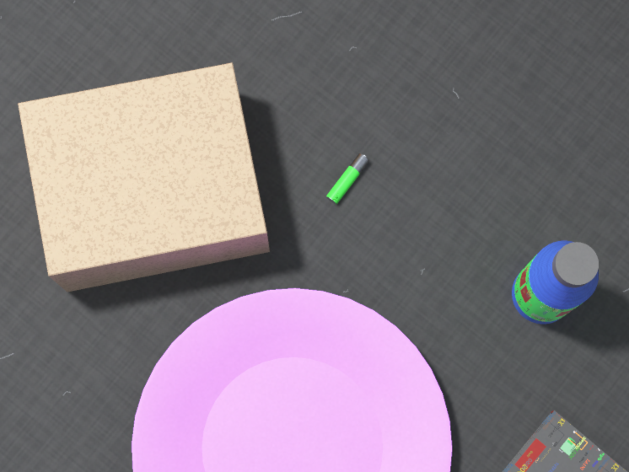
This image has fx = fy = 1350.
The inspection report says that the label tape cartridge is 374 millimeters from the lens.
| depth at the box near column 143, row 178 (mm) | 997 |
